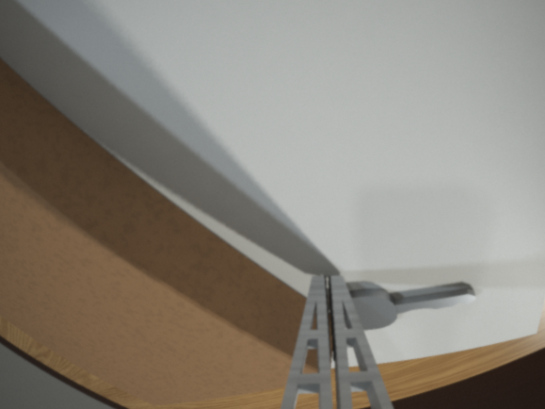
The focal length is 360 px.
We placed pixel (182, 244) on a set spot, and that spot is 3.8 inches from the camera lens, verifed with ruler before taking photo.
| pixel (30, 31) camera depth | 2.8 inches |
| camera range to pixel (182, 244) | 3.8 inches |
